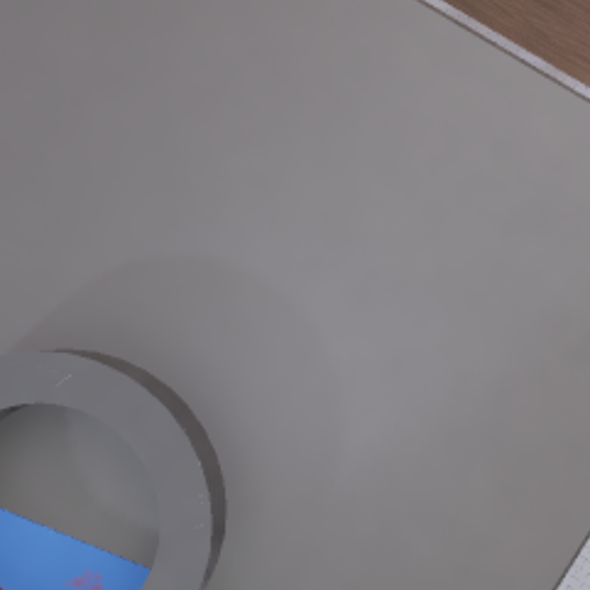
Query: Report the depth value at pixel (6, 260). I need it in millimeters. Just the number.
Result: 314
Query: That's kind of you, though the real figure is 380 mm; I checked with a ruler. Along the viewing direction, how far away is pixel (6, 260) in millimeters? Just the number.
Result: 380
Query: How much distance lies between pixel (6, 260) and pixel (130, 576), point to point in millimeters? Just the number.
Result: 140
